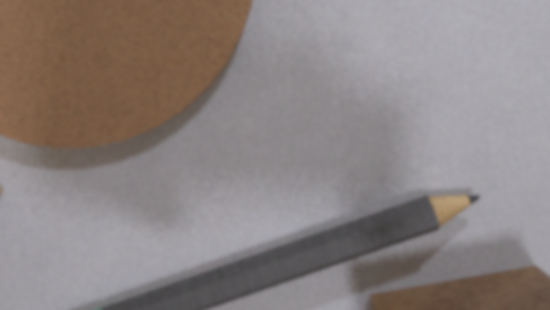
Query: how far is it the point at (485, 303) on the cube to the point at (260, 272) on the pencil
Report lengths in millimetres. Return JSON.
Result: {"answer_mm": 57}
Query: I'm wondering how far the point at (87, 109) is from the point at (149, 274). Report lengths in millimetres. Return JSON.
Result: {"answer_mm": 48}
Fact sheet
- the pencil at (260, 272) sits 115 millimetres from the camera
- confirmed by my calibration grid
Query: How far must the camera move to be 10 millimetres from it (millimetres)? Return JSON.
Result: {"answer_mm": 105}
